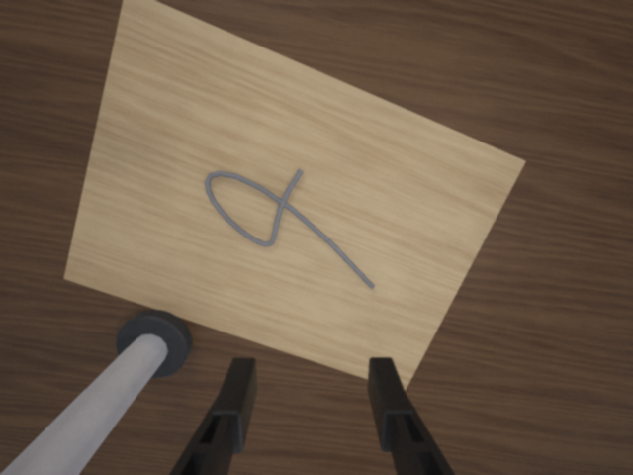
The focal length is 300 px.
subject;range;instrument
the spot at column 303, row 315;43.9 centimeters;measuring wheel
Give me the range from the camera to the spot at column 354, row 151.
about 38.8 centimeters
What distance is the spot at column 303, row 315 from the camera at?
43.9 centimeters
